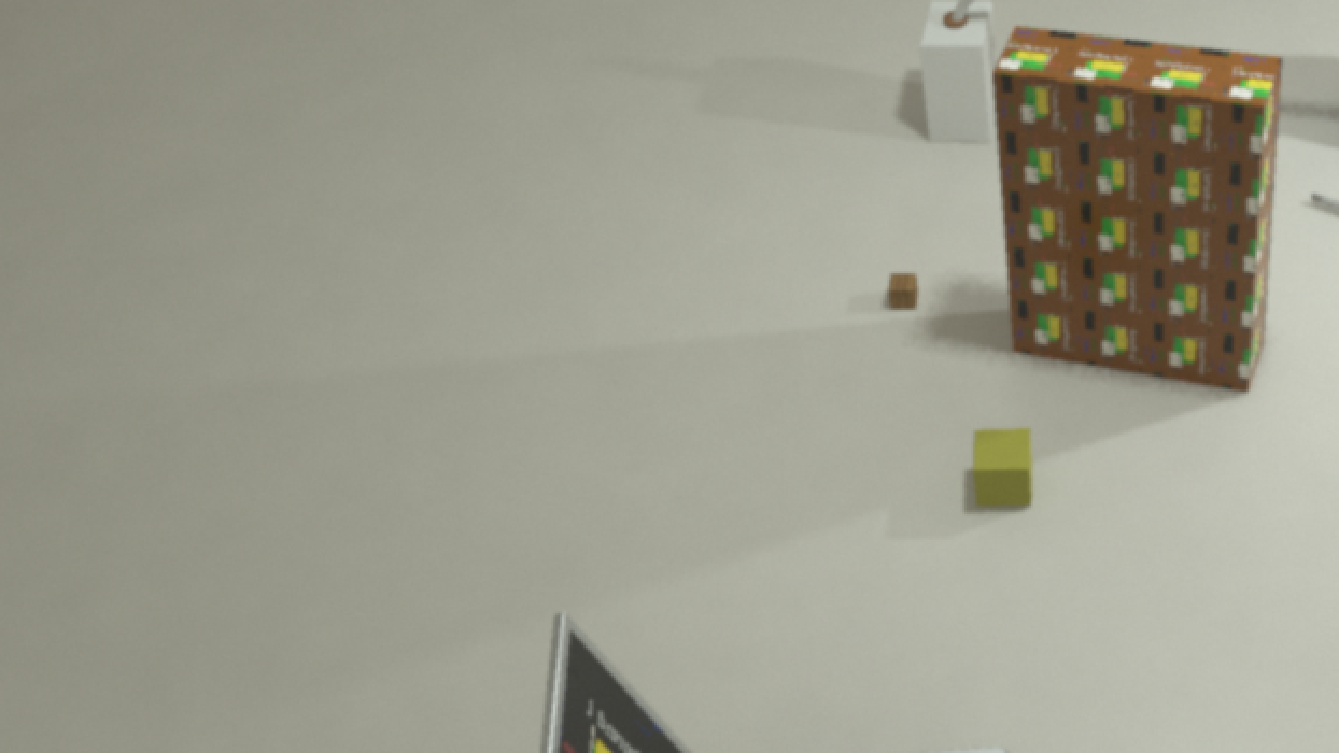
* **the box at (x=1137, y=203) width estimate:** 0.7 ft.
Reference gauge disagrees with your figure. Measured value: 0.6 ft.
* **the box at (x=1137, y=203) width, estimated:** 0.6 ft.
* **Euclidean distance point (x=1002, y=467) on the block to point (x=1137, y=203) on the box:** 0.7 ft.
